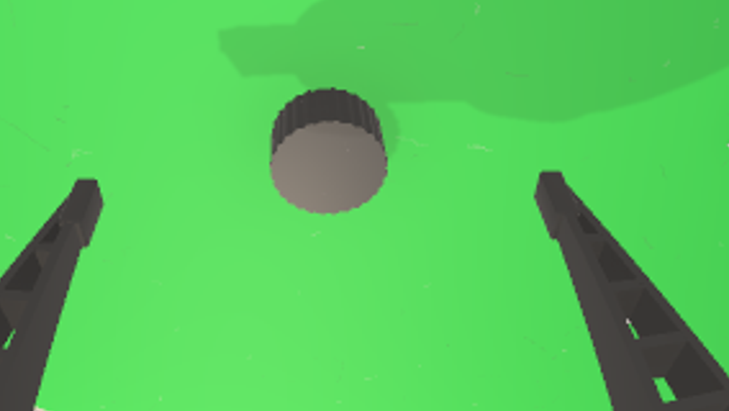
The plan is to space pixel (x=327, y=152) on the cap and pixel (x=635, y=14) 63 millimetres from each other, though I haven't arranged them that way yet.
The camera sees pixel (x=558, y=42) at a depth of 224 millimetres.
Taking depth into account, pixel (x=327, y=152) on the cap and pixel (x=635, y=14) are 127 millimetres apart.
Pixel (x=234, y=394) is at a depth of 354 millimetres.
